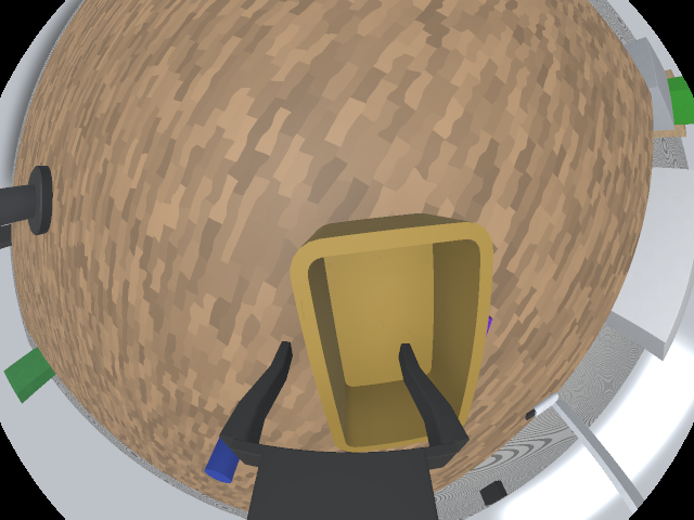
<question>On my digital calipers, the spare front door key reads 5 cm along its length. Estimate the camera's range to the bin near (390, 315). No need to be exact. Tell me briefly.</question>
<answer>The distance from the camera to the bin near (390, 315) is 14 cm.</answer>
